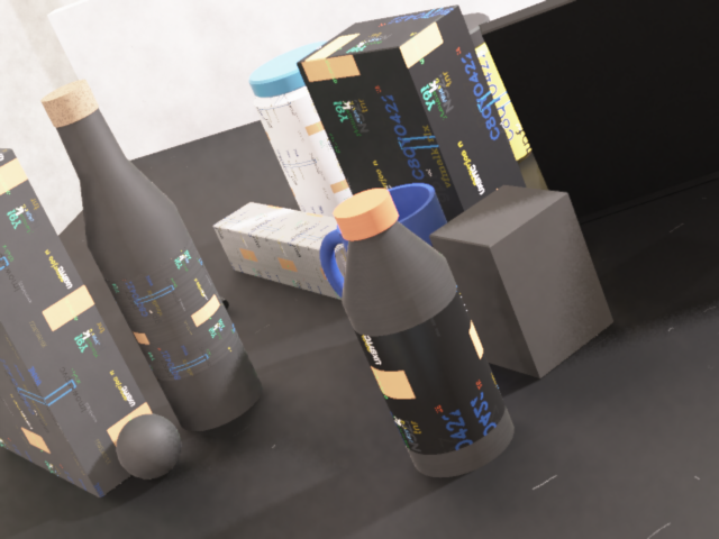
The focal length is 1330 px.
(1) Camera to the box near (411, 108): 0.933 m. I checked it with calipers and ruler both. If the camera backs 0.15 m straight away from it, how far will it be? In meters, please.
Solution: 1.083 m.
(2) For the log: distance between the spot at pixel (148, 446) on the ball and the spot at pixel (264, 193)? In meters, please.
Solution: 0.514 m.
